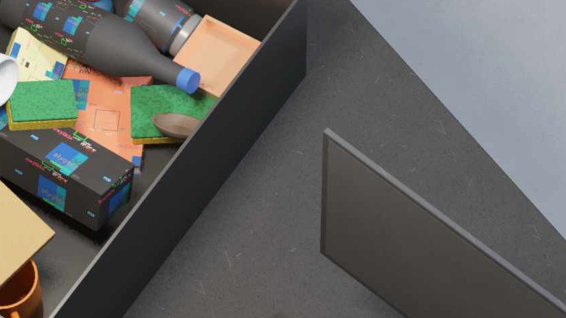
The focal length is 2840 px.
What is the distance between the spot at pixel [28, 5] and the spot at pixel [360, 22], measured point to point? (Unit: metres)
Roughly 0.46 m.
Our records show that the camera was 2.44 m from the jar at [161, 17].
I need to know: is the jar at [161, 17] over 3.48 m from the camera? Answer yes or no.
No.
